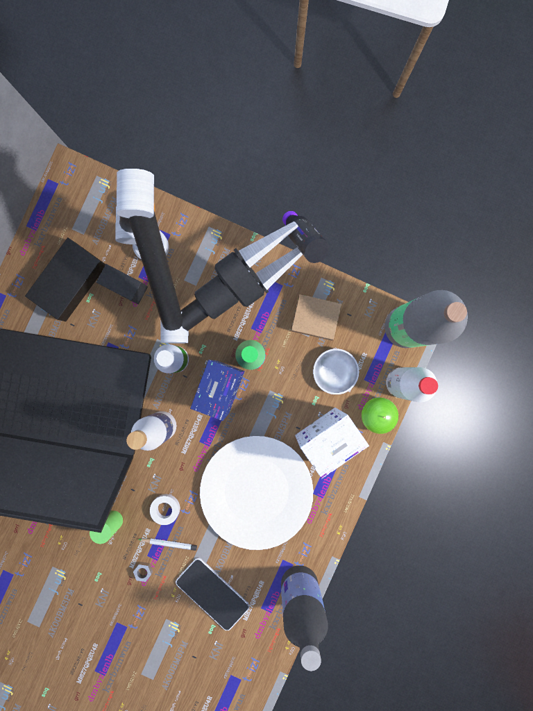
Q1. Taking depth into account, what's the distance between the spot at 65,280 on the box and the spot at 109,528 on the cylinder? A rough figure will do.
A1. 49 cm

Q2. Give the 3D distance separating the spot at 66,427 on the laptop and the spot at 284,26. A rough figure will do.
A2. 172 cm

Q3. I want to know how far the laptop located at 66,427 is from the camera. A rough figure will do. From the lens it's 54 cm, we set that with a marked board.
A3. 54 cm

